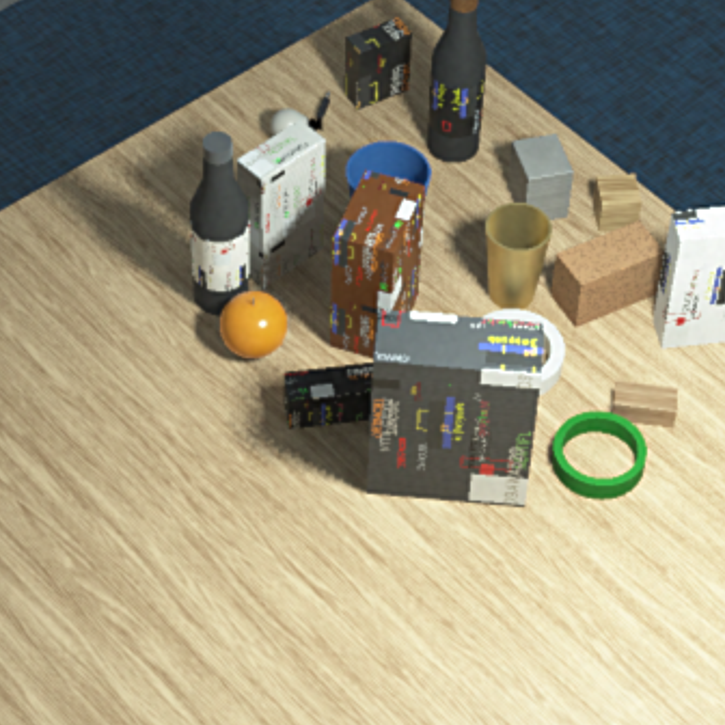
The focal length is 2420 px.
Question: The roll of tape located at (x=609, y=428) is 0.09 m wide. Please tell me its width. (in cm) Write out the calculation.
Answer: Physical size = 9.0 cm, as given
There's nothing to calculate: the width is 9.0 cm.
